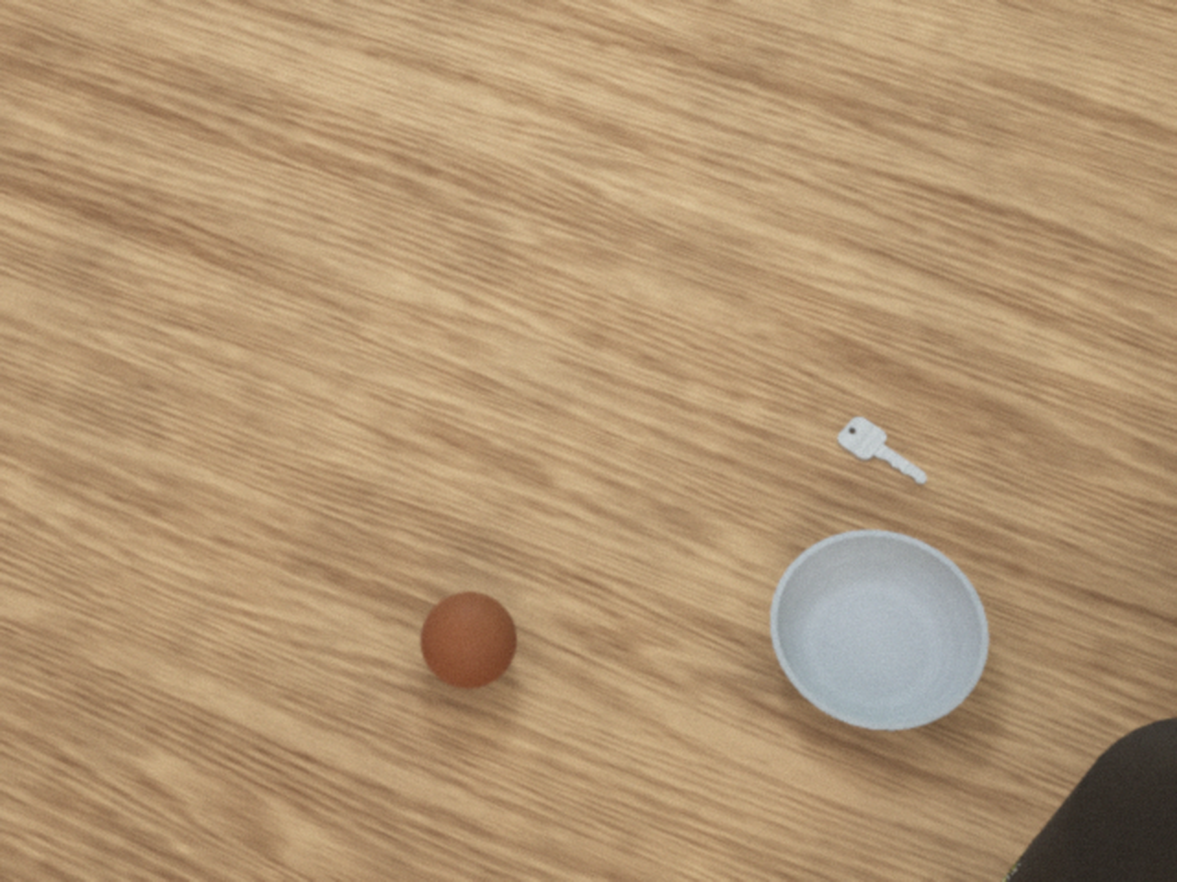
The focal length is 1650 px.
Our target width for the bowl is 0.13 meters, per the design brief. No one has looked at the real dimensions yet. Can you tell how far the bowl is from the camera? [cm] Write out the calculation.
Real size ≈ 9.5 cm
Edges: (771, 629), (986, 629)
Size in the image = 986 - 771 = 215 px
Distance = focal length × real size / size in the image = 1650 × 9.5 / 215 = 72.9 cm
